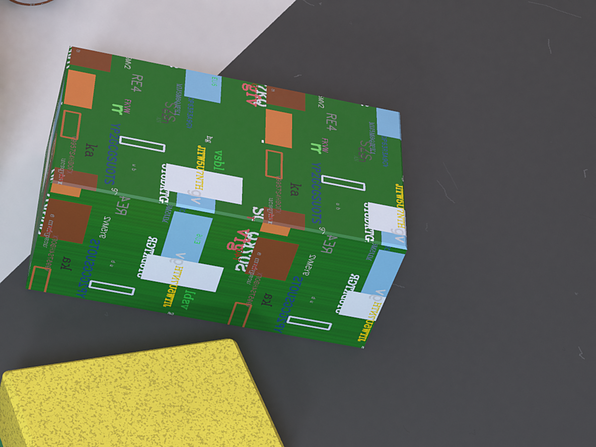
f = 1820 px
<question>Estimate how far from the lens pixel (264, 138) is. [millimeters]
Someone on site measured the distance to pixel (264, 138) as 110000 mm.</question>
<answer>It looks closer to 694 mm, so I'd double-check that 110000 mm.</answer>
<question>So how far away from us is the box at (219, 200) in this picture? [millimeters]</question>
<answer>665 mm</answer>
